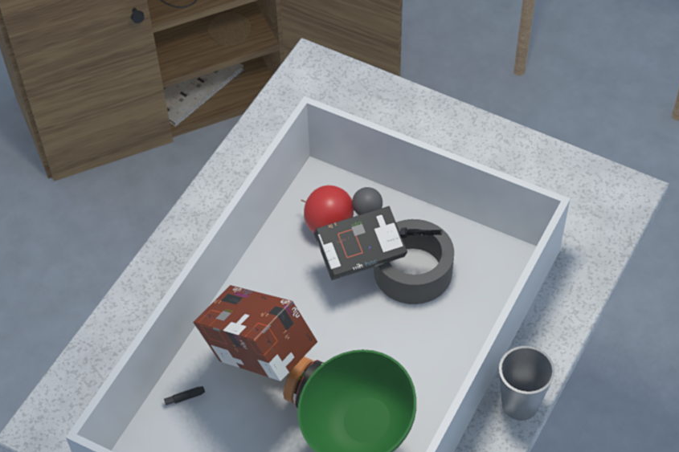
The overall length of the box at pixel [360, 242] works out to 0.11 m.
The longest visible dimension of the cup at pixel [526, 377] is 0.09 m.
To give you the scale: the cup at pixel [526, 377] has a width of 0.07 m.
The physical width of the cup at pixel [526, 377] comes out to 0.07 m.
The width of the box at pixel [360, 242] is 0.08 m.
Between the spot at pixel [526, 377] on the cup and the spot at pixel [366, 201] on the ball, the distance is 0.35 m.
